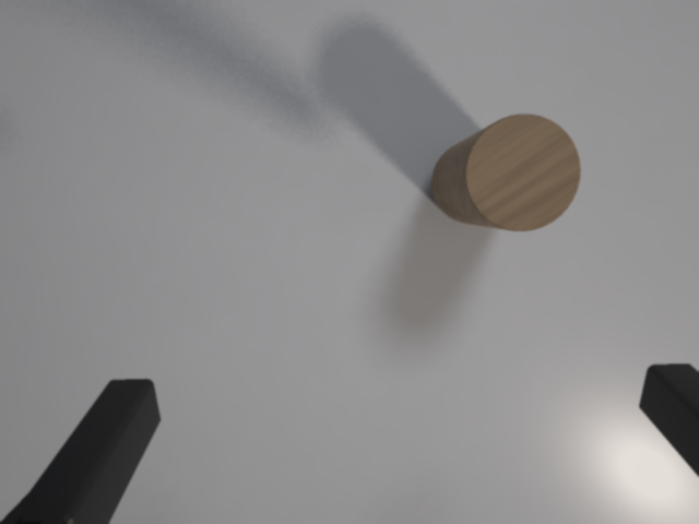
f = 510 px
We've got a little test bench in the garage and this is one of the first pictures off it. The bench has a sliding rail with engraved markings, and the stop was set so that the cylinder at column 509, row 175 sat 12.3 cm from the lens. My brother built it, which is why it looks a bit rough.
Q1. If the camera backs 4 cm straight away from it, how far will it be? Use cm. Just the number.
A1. 16.3

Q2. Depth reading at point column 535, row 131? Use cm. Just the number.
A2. 12.2

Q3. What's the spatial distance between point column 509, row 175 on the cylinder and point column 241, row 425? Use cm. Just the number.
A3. 12.5

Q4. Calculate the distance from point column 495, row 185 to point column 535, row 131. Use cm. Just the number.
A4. 1.6

